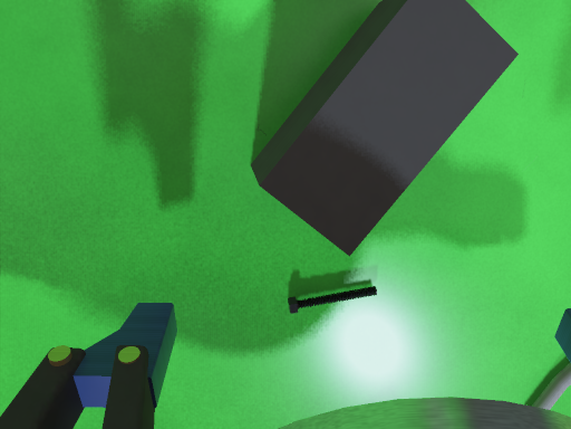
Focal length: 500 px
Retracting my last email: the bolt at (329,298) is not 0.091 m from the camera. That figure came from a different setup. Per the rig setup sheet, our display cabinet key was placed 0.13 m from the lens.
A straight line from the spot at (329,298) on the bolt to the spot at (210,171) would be 0.051 m long.
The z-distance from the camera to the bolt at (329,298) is 0.148 m.
